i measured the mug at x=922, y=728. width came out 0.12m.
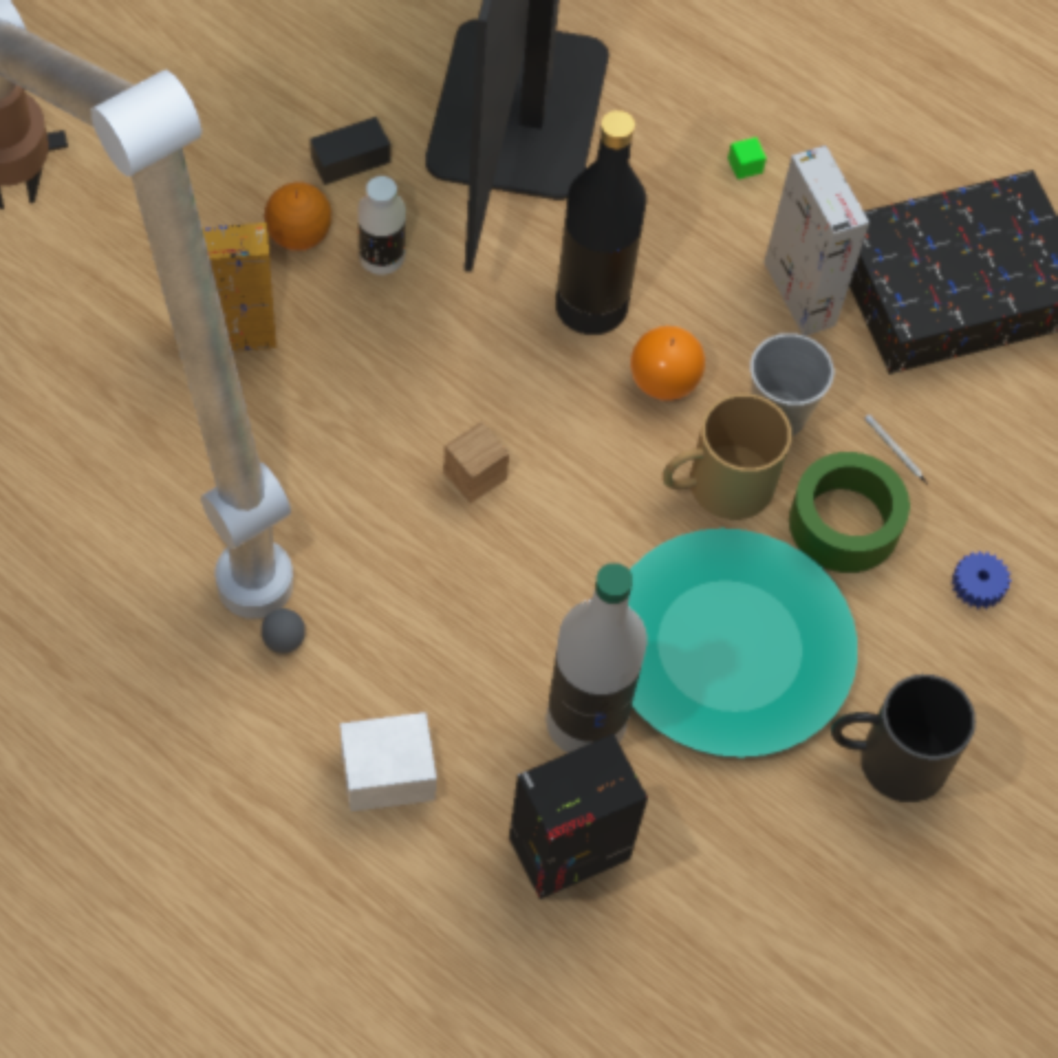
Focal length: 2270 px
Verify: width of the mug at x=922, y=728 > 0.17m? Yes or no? No
